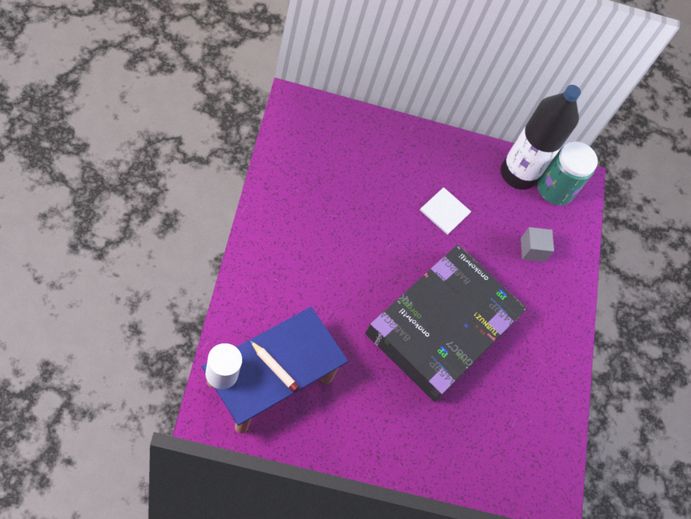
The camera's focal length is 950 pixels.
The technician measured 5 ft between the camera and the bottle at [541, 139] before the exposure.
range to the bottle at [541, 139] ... 5 ft
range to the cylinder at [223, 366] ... 4 ft
